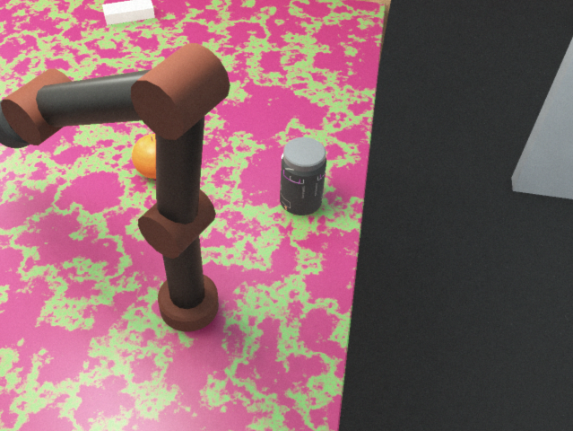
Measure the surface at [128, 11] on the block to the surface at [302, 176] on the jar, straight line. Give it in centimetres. 65.4
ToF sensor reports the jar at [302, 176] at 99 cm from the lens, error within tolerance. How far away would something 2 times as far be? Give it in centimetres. 198
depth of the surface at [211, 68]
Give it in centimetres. 61
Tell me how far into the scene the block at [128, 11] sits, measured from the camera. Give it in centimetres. 138.6
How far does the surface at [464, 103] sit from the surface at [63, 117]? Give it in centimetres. 209.9
